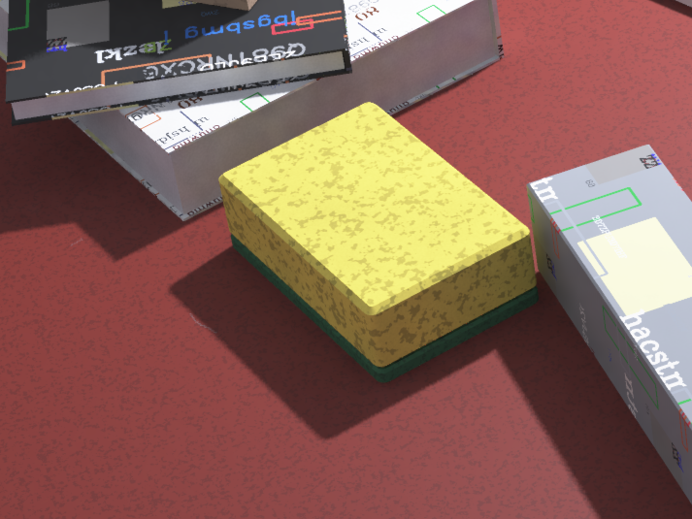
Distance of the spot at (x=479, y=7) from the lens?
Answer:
about 44.9 in
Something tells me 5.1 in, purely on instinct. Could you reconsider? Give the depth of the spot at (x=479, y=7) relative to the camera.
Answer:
about 44.9 in
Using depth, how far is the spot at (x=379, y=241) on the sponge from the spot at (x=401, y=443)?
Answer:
about 2.8 in
